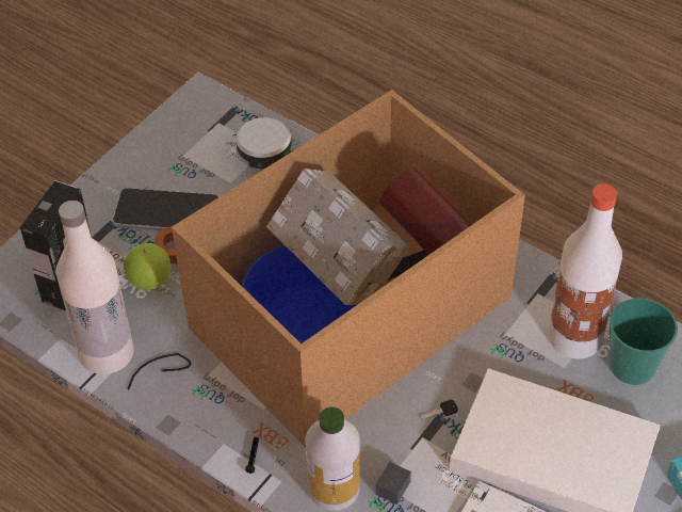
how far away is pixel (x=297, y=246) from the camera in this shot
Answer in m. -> 1.85
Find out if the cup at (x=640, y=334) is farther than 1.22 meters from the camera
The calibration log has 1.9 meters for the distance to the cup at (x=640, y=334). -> yes
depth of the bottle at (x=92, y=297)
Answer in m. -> 1.78
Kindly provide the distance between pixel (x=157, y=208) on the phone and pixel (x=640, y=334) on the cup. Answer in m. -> 0.73
